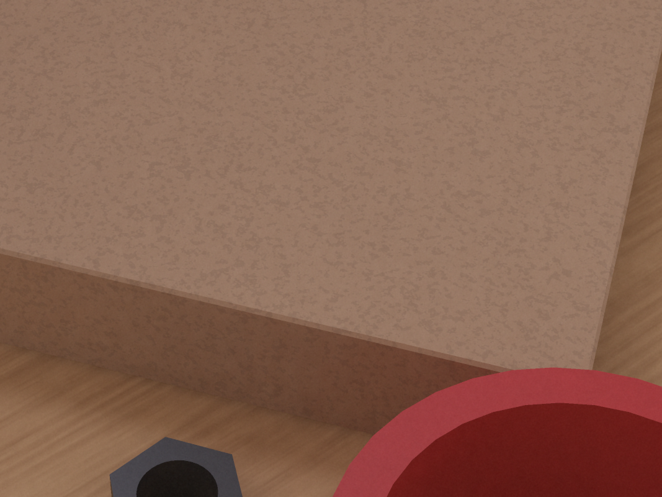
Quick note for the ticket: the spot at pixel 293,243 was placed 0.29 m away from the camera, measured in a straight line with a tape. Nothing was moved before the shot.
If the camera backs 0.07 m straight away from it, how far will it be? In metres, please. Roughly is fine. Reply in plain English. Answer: That comes to 0.36 m.
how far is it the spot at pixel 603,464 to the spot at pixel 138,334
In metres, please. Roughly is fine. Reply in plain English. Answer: In the real scene, the spot at pixel 603,464 and the spot at pixel 138,334 are separated by 0.09 m, point to point.
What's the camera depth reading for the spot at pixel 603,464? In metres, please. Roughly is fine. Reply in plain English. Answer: The depth of the spot at pixel 603,464 is 0.26 m.
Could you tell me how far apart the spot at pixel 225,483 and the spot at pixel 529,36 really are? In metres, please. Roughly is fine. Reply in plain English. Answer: A string stretched from the spot at pixel 225,483 to the spot at pixel 529,36 would measure 0.12 m.
